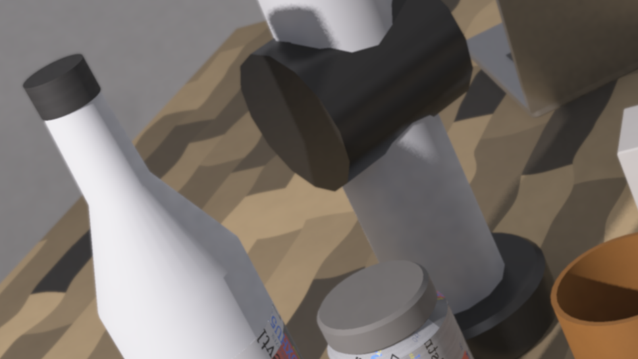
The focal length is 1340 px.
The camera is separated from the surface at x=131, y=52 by 4674 mm.
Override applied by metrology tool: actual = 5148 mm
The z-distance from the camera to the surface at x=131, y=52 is 5148 mm.
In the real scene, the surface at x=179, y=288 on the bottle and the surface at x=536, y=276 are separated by 300 mm, point to point.
